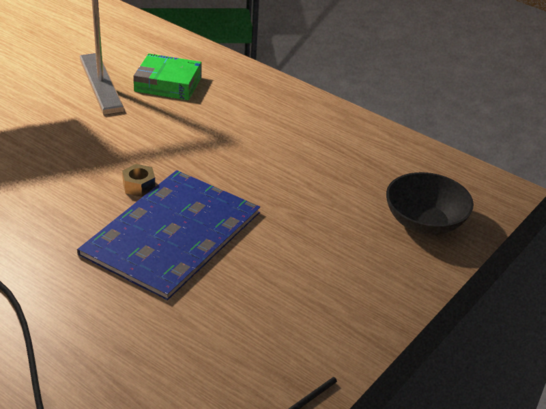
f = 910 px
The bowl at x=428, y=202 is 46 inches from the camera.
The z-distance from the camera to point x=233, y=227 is 43 inches.
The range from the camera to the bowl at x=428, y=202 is 46 inches.
